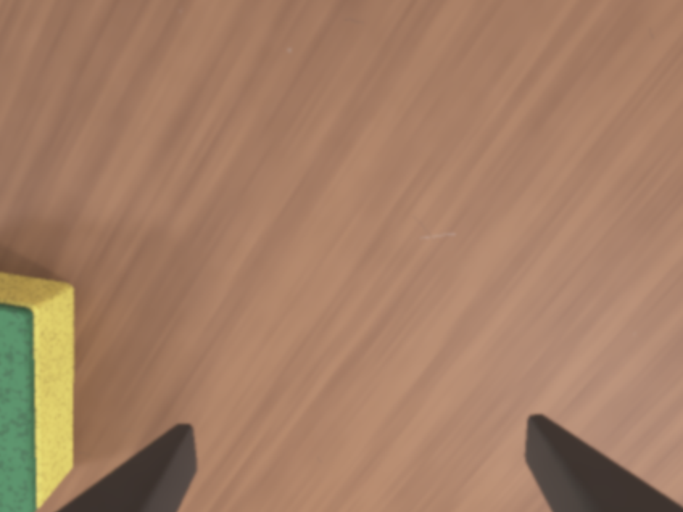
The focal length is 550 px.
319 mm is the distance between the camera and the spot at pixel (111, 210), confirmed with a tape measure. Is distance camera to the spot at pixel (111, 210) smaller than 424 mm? yes
